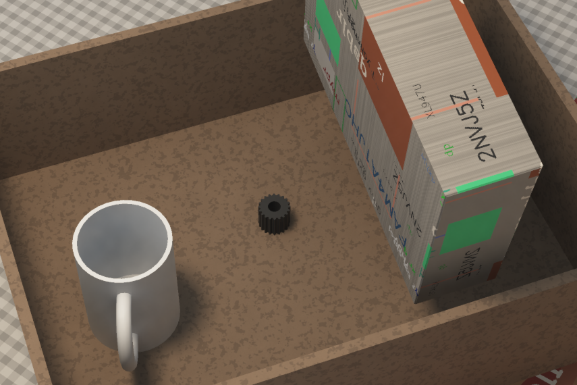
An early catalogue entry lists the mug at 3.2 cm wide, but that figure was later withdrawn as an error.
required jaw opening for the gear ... 2.3 cm
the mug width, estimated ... 6.4 cm
